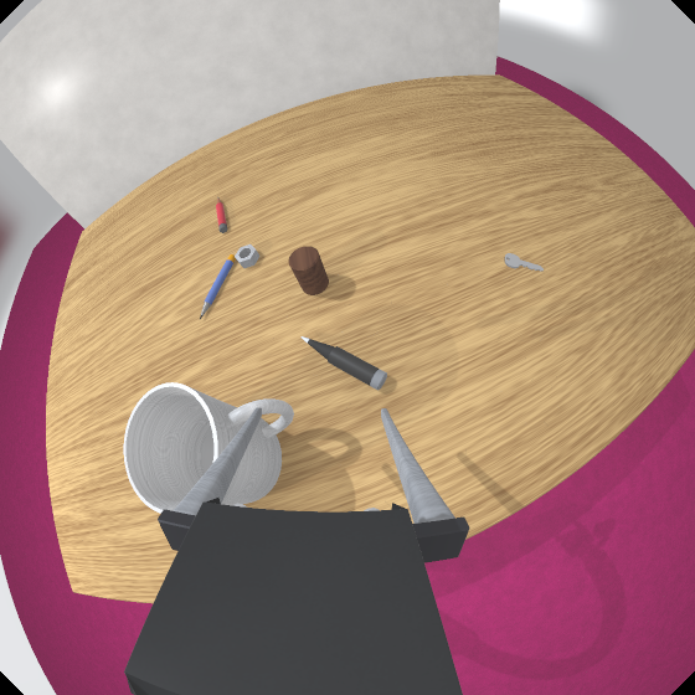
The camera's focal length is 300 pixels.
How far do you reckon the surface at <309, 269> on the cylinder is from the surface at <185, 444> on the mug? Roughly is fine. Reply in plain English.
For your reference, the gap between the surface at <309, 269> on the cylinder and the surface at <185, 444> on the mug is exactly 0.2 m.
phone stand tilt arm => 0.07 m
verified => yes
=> Straight line: 0.2 m.
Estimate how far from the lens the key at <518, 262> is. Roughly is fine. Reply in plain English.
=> 0.28 m from the camera.
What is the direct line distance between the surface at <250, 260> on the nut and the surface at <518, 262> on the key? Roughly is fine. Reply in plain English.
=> Straight line: 0.31 m.
